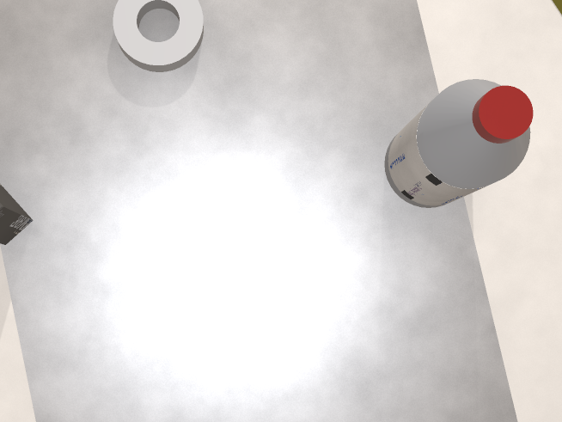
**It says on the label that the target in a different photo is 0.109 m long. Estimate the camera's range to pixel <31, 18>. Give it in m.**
0.672 m

